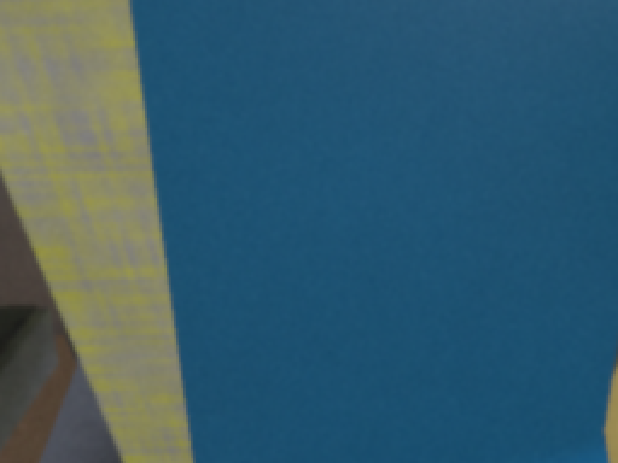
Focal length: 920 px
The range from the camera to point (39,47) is 8.6 inches.
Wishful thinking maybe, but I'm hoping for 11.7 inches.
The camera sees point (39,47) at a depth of 8.6 inches.
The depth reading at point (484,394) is 11.4 inches.
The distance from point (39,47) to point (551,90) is 4.7 inches.
